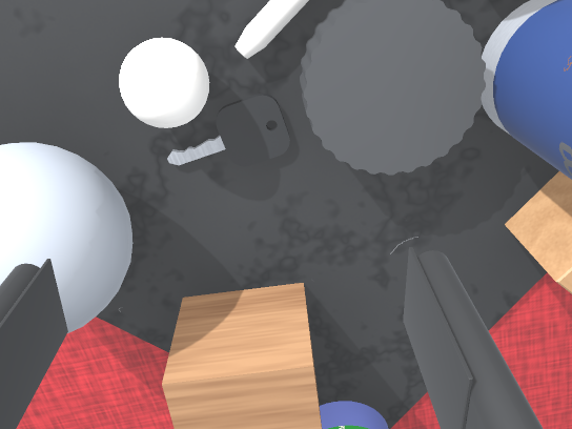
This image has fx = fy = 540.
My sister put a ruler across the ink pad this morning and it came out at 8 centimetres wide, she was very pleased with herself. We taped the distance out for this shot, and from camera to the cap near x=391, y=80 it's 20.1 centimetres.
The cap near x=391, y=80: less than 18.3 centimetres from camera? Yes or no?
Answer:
no
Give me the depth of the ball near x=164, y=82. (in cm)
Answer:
19.2 centimetres
